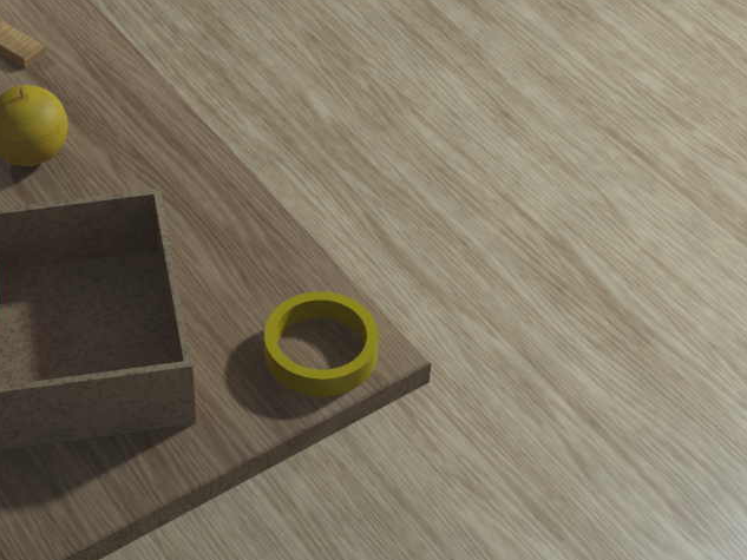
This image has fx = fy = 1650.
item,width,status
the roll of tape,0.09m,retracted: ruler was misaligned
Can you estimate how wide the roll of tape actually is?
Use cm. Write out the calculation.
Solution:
Depth ≈ 137.0 cm
Edge pixels: (264, 344), (377, 344)
Size in the image = 377 − 264 = 113 px
Physical size = depth × size in the image ÷ focal length = 137.0 × 113 ÷ 1650 = 9.4 cm
